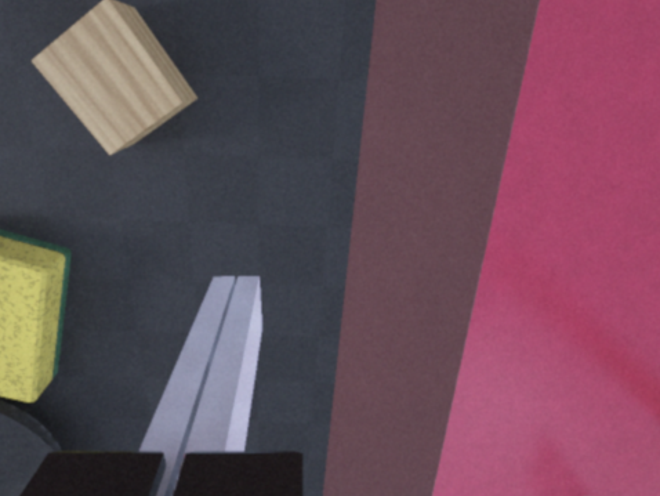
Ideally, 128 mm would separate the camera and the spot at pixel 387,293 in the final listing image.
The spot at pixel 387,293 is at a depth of 249 mm.
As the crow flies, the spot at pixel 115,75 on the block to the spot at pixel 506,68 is 192 mm.
